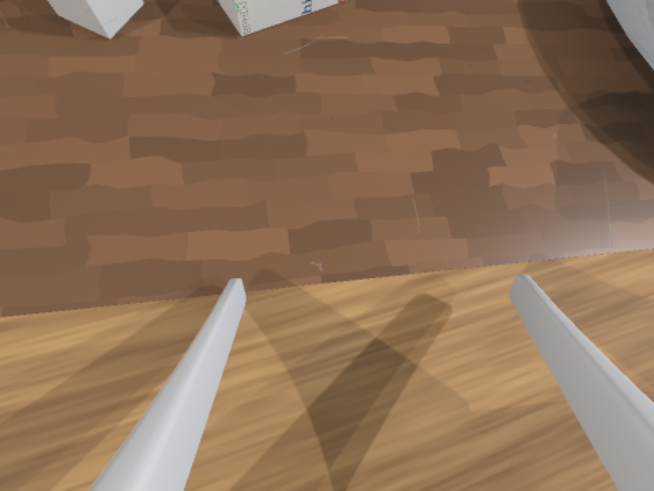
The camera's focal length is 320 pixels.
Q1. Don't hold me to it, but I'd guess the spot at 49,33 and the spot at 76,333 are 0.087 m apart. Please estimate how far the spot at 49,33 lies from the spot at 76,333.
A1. 0.121 m

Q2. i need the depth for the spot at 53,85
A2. 0.129 m

